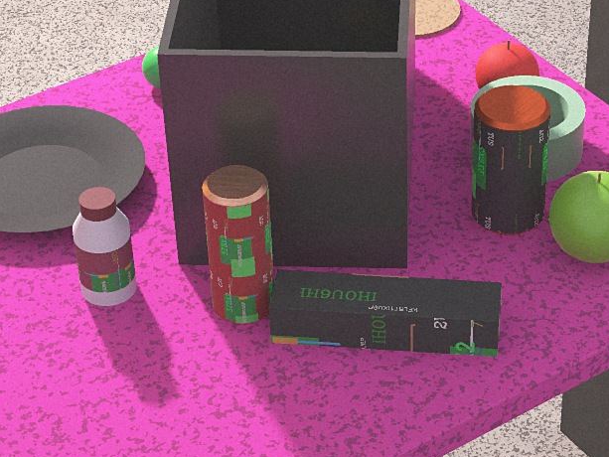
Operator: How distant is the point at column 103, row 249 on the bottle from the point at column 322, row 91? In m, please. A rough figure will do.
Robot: 0.2
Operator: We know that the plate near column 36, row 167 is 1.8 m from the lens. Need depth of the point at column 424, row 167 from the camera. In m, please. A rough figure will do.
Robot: 1.8
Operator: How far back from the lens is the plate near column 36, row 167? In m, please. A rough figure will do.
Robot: 1.8
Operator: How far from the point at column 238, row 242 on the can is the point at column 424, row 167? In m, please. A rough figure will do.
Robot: 0.3
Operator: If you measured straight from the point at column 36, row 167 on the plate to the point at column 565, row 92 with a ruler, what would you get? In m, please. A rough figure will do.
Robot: 0.5
